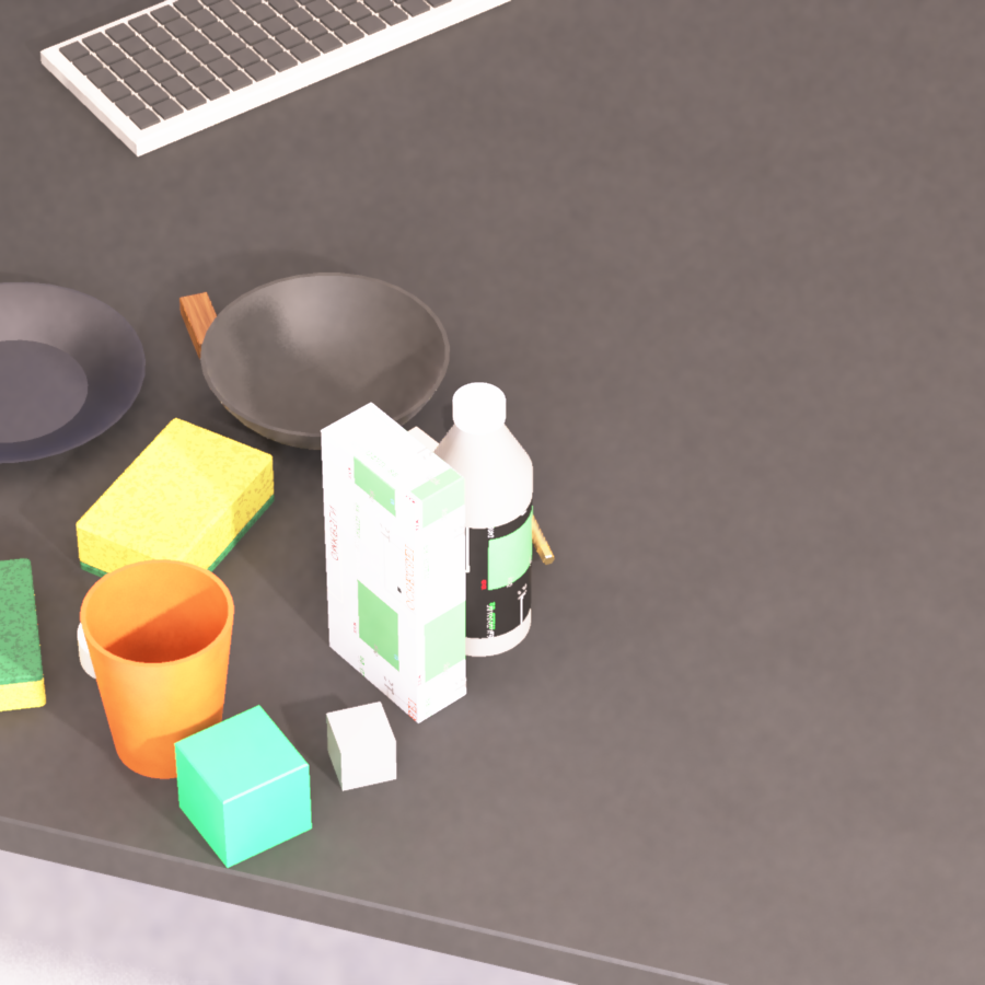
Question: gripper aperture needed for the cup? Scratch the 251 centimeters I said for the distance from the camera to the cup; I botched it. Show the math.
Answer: Depth ≈ 223.2 cm
Edges: (93, 668), (227, 668)
Size in pixels = 227 − 93 = 134 px
Focal length ≈ 3910 px
Physical size = depth × size in pixels / focal length = 223.2 × 134 / 3910 = 7.6 cm
